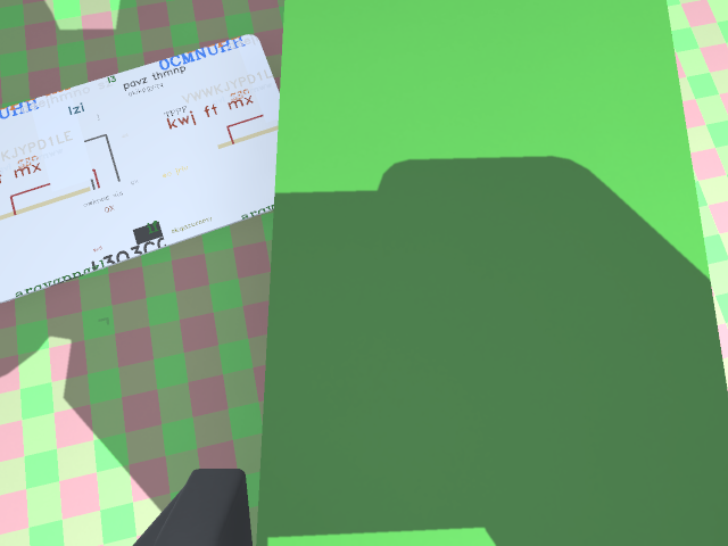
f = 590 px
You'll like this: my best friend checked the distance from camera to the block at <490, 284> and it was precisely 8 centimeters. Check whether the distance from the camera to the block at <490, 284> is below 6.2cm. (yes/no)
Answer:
no
